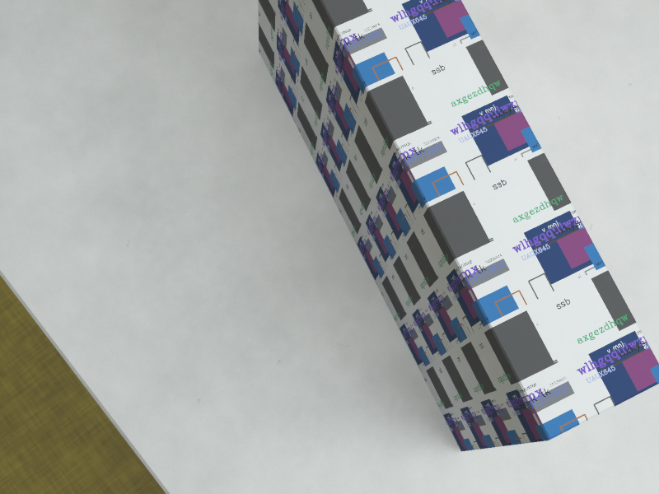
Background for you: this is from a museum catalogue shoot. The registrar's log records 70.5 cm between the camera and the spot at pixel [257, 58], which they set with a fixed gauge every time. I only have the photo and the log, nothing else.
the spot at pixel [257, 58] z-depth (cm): 70.5
